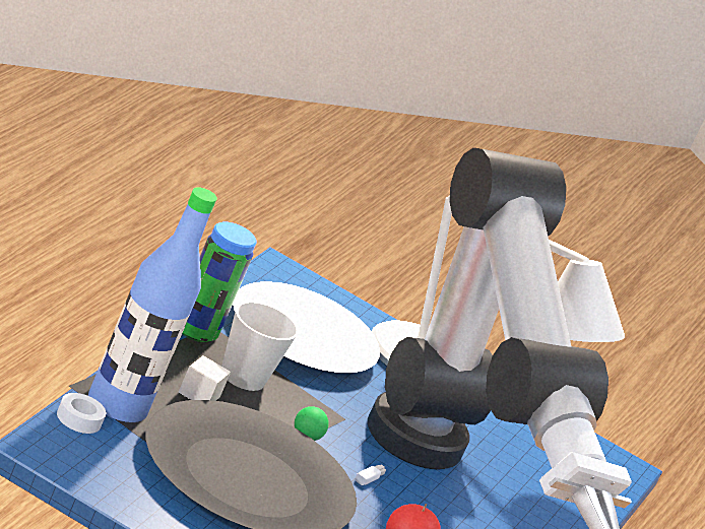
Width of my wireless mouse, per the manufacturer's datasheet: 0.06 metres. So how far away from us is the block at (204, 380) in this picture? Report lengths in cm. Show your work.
Real size: about 4.8 cm
Endpoints: (186, 372), (222, 390)
Size in pixels = sqrt((222 - 186)^2 + (390 - 372)^2) = 40 px
Focal length: about 2940 px
Distance = focal length * real size / size in pixels = 2940 * 4.8 / 40 = 352.8 cm
